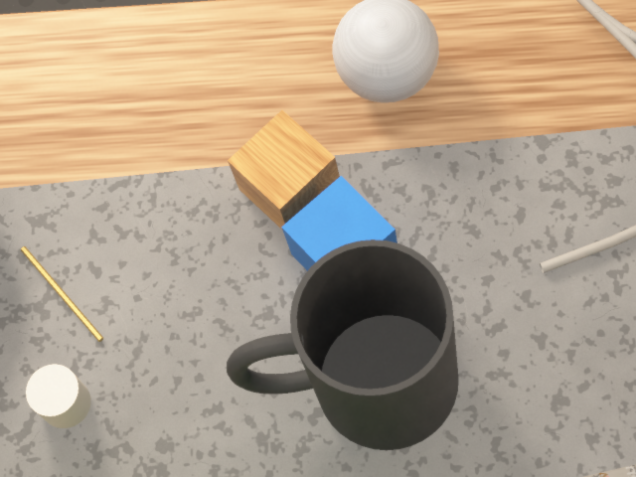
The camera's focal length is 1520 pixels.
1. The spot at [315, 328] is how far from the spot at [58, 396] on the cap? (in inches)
5.4 inches
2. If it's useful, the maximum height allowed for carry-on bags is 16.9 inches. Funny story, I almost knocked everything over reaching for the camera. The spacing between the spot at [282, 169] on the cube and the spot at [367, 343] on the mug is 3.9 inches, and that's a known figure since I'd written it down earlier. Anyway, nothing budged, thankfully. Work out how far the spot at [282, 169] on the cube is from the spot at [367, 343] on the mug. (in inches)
3.9 inches
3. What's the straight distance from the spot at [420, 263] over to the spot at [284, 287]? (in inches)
5.2 inches
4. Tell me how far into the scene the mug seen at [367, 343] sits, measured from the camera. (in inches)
30.7 inches
